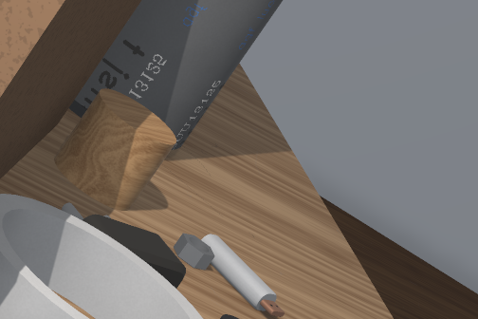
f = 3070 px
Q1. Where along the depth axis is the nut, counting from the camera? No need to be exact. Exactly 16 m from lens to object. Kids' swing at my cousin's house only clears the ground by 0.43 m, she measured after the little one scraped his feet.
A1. 16 m can't be right. It looks like about 1.14 m.

